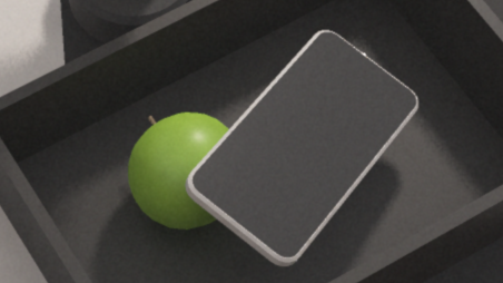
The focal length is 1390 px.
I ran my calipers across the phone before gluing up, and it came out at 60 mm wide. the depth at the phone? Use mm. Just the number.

635

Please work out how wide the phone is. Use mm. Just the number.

60

